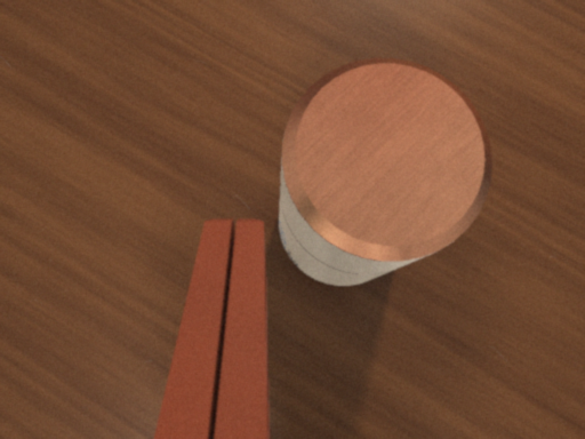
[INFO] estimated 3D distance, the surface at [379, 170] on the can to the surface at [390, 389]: 5.8 inches.
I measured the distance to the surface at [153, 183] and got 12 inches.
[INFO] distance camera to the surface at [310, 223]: 6.8 inches.
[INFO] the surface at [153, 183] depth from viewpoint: 12 inches.
